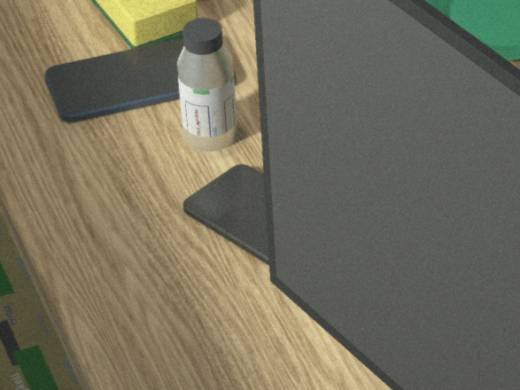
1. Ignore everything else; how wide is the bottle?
My estimate is 0.04 metres.
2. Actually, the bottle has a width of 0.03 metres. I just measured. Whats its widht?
The stated value is 0.03 metres.
